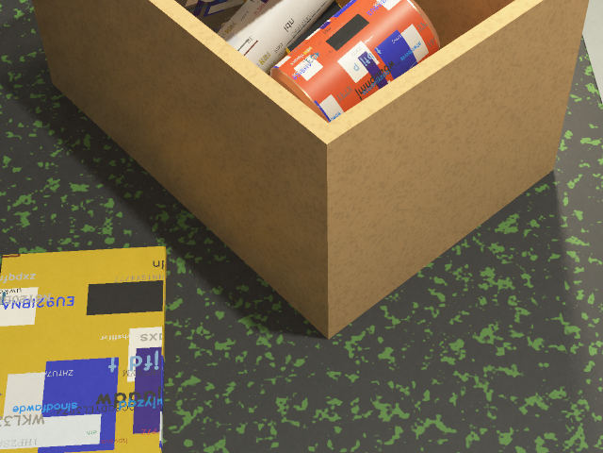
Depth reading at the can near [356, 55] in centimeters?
I'd estimate 85.7 centimeters.
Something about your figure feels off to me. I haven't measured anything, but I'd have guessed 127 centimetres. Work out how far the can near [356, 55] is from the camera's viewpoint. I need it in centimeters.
Estimated at 85.7 centimeters.
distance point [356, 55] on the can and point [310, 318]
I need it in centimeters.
21.1 centimeters
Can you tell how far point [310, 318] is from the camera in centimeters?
Roughly 93.6 centimeters from the viewpoint.
